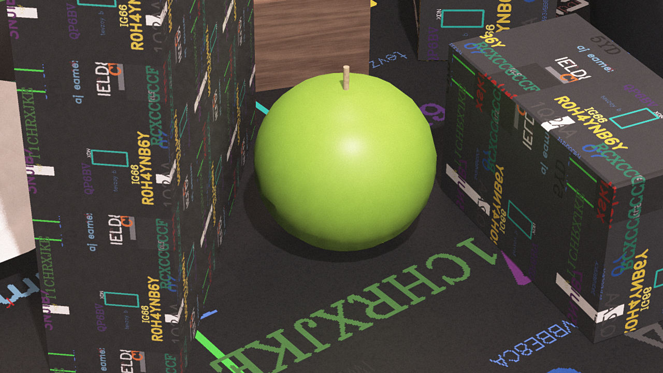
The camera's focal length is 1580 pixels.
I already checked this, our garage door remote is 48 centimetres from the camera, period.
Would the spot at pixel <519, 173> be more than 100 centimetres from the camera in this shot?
No.
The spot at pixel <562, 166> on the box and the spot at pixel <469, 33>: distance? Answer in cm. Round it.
20 centimetres.
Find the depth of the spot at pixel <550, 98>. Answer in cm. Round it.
63 centimetres.
